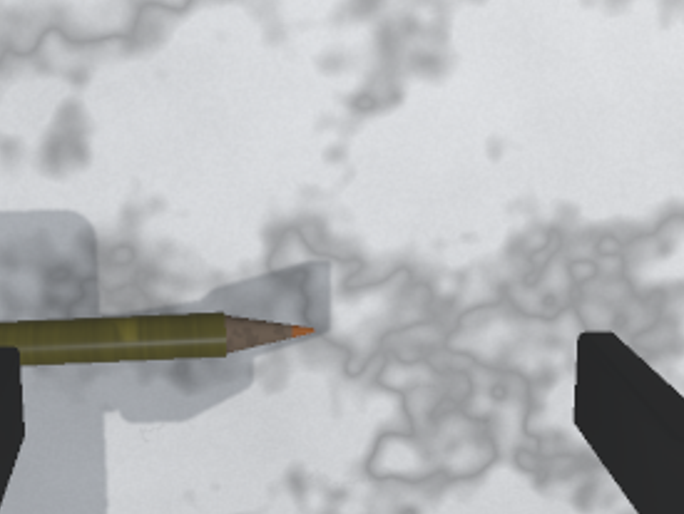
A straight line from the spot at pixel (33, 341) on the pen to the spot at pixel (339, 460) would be 6cm long.
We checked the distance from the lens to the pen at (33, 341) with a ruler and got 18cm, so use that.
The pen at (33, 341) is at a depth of 18cm.
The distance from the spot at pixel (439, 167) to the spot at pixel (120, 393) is 7cm.
